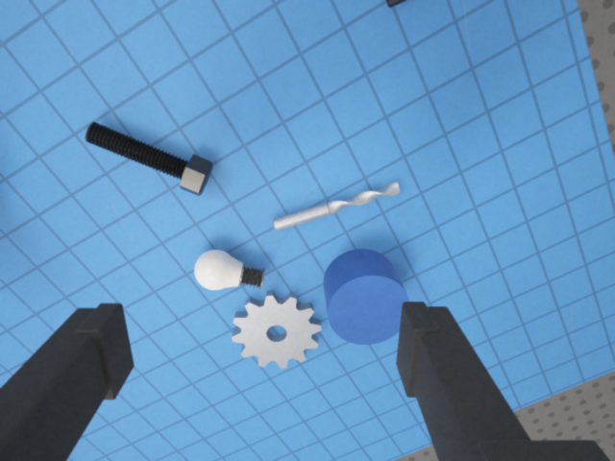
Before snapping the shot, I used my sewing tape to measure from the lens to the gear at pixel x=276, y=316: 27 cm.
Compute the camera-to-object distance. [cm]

27 cm

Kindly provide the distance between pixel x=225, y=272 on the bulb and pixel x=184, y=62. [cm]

Roughly 11.9 cm

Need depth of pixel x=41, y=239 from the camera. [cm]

Roughly 24.9 cm

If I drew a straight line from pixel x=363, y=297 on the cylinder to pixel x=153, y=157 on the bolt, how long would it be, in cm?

Roughly 14.3 cm

